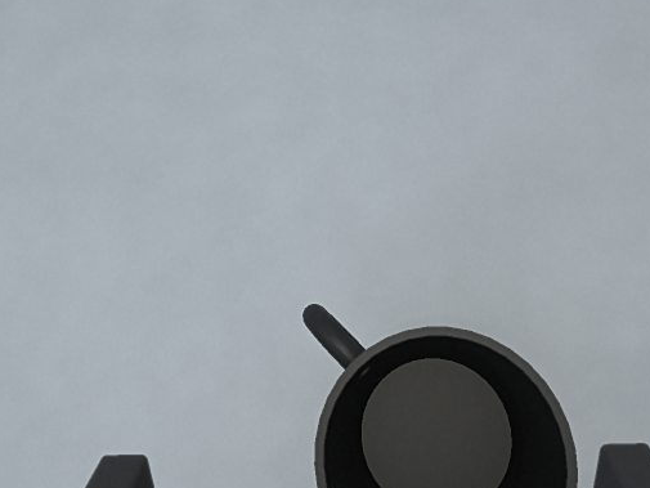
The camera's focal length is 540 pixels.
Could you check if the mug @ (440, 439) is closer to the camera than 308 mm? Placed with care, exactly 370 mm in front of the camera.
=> No.
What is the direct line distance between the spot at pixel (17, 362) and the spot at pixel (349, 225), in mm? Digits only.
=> 288
